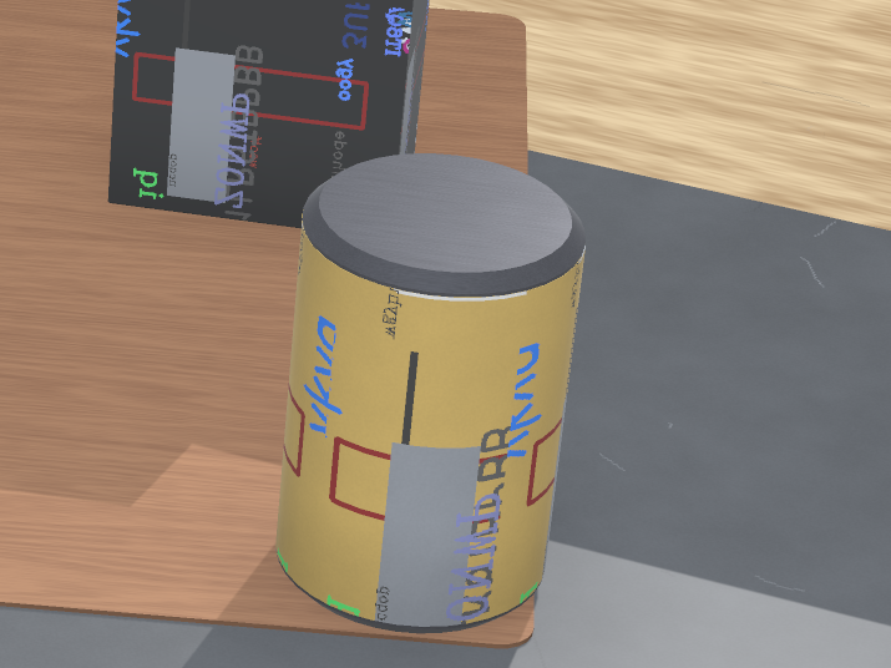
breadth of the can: 73 millimetres
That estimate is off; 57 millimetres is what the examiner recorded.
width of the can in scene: 57 millimetres
